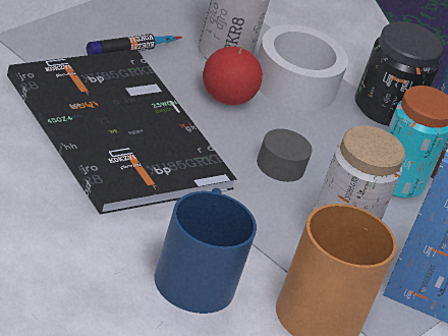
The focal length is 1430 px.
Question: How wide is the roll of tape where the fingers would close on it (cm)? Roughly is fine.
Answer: ~10 cm

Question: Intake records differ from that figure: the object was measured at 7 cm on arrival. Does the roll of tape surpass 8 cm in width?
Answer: no

